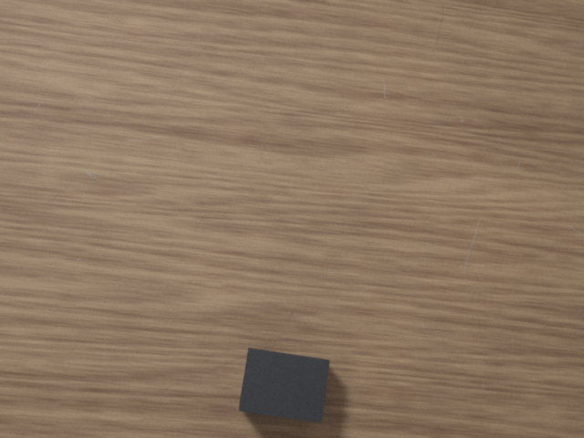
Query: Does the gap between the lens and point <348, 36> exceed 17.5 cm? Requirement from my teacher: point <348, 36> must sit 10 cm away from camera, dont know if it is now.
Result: Yes.
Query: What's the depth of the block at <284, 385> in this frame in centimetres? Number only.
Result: 19.4
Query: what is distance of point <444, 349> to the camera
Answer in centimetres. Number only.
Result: 21.7
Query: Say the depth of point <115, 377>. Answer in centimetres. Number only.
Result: 20.2
